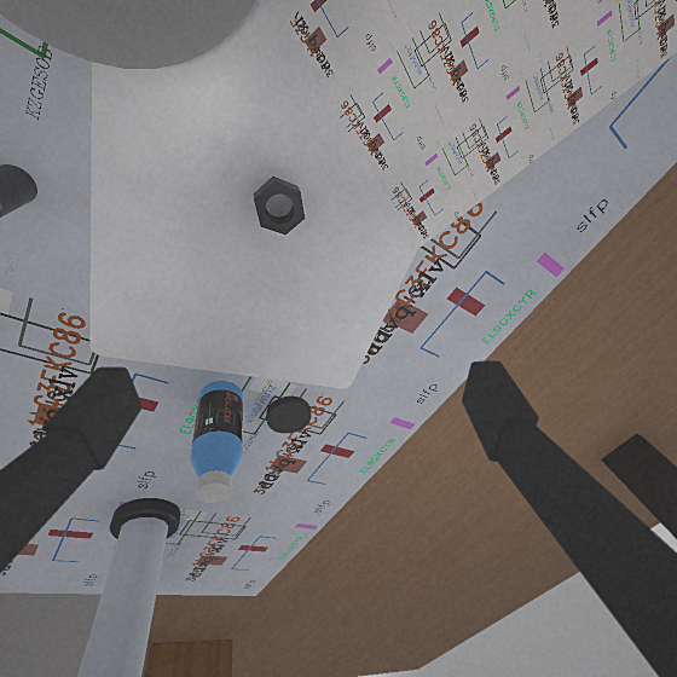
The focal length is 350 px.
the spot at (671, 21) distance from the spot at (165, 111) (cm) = 42
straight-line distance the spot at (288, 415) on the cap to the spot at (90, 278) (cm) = 25
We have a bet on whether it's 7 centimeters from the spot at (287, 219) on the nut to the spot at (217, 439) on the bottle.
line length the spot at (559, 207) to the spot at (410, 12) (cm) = 24
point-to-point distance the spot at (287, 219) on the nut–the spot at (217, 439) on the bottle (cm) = 22
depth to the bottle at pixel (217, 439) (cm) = 34
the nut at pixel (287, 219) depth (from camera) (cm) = 31
